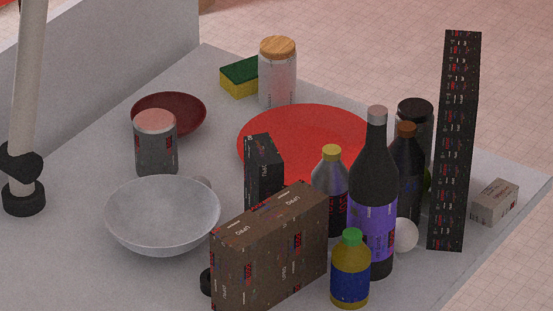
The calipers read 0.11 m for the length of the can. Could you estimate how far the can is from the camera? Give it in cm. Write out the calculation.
Actual size = 11.0 cm (given)
Endpoints: (153, 108), (157, 174)
Apparent size = √((157 − 153)² + (174 − 108)²) = 66 px
Focal length ≈ 1470 px
Depth = focal length × actual size / apparent size = 1470 × 11.0 / 66 = 245.0 cm
